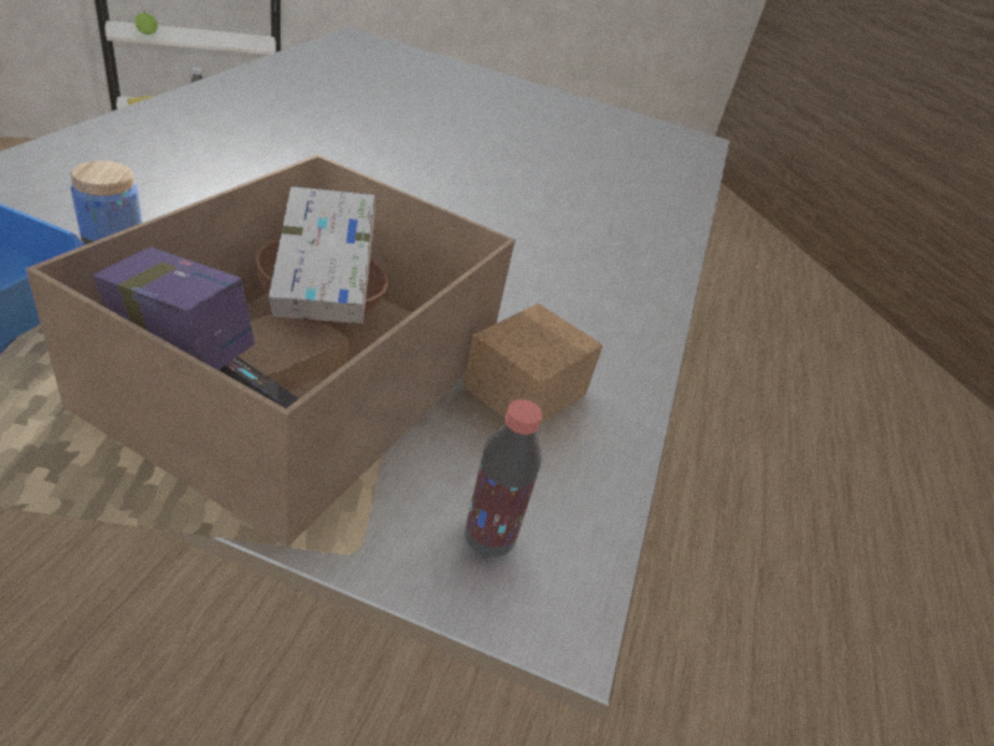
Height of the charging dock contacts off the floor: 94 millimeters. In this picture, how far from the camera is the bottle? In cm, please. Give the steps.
Actual span ~ 5.2 cm
Endpoints: (478, 471), (533, 484)
Span in the image = sqrt((533 - 478)**2 + (484 - 471)**2) = 57 px
Focal length ~ 710 px
Distance from the camera = focal length * actual span / span in the image = 710 * 5.2 / 57 = 64.8 cm
